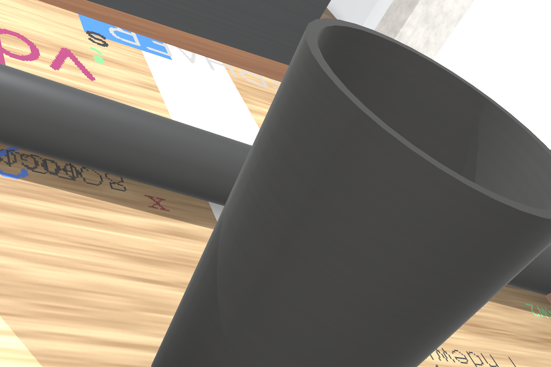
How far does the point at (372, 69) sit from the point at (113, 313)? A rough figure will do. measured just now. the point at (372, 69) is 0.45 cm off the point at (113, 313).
That 0.45 cm doesn't fit this picture. I'd estimate 10 cm.

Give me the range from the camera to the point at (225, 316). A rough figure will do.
Looks like 19 cm.

